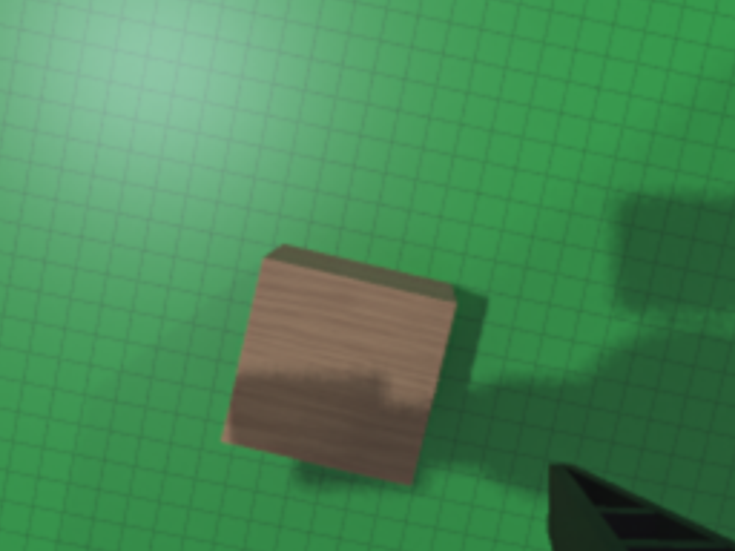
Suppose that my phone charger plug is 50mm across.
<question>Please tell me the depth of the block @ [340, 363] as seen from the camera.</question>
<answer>The depth of the block @ [340, 363] is 235mm.</answer>
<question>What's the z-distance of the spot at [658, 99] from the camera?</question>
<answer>The depth of the spot at [658, 99] is 256mm.</answer>
